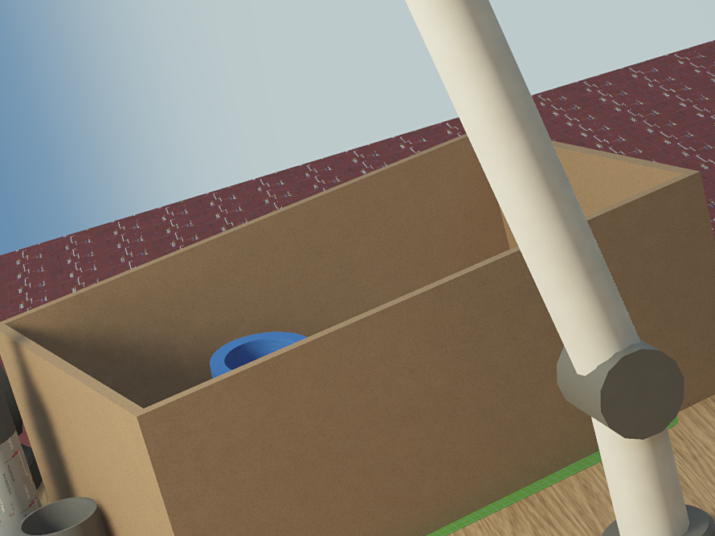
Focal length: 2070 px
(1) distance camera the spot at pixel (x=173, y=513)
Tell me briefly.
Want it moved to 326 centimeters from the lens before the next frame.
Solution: Seen from the camera, the spot at pixel (x=173, y=513) lies at a depth of 177 centimeters.
